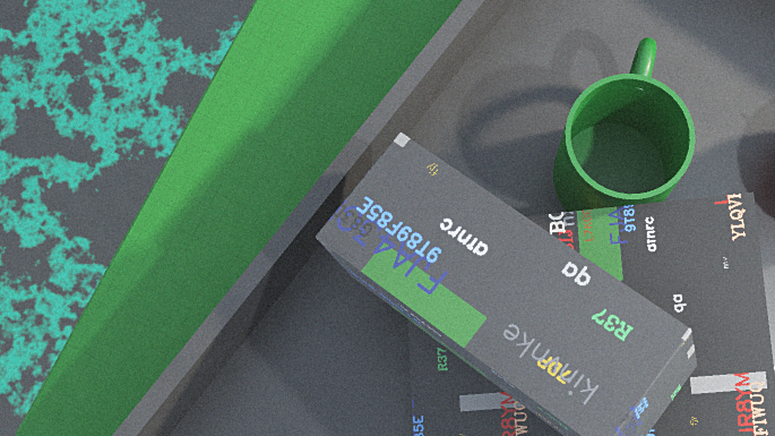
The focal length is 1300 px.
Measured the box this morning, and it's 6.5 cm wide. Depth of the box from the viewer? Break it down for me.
Physical span = 6.5 cm (given)
Edges: (463, 359), (554, 238)
Span in pixels = sqrt((554 - 463)^2 + (359 - 238)^2) = 151 px
Depth = focal length * physical span / span in pixels = 1300 * 6.5 / 151 = 56.0 cm
